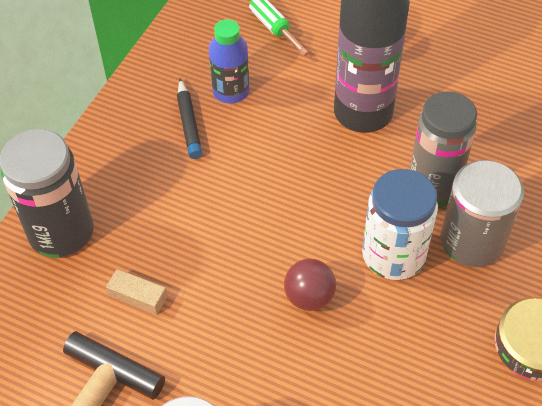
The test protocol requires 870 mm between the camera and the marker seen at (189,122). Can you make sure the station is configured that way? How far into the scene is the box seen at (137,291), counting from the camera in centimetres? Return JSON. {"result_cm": 102.6}
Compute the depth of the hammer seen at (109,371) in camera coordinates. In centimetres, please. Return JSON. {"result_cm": 96.9}
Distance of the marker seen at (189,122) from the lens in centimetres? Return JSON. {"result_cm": 116.6}
